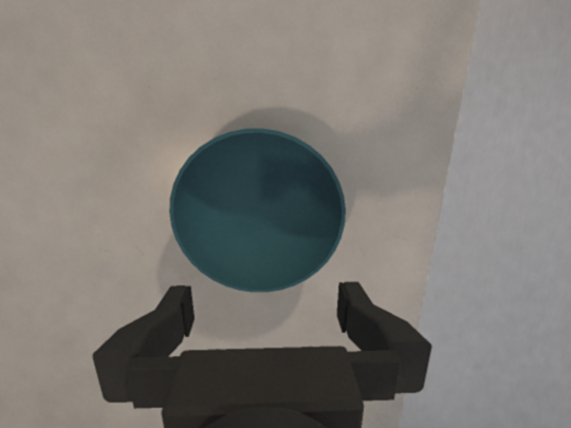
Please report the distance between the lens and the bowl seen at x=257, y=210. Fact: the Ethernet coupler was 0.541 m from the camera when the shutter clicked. 0.283 m.
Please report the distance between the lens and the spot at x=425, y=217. 0.292 m.
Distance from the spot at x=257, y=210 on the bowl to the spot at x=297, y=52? 0.133 m.
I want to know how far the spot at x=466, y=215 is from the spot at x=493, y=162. 0.182 m.
